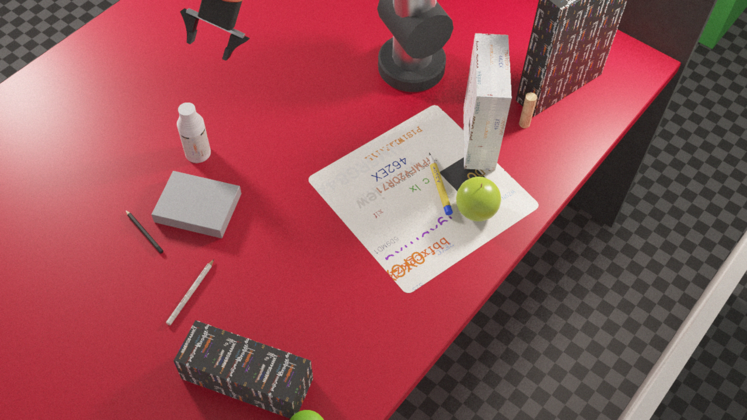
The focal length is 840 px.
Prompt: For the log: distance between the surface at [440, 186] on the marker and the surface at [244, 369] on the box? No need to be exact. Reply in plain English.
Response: Somewhere around 51 centimeters.

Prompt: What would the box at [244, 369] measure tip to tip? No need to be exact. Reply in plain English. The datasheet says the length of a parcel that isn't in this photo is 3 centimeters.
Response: 21 centimeters or so.

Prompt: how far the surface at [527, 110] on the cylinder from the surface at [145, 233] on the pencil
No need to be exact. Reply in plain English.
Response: Around 75 centimeters, point to point.

